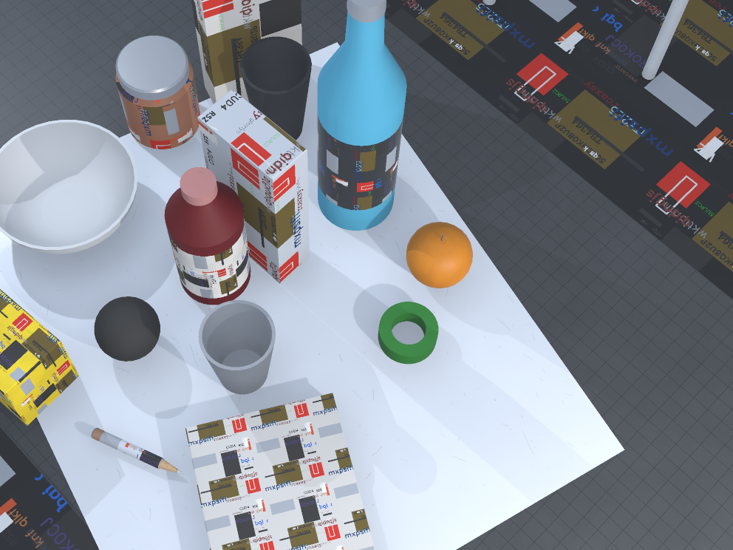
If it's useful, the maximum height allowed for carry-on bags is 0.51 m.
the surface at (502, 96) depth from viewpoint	2.27 m
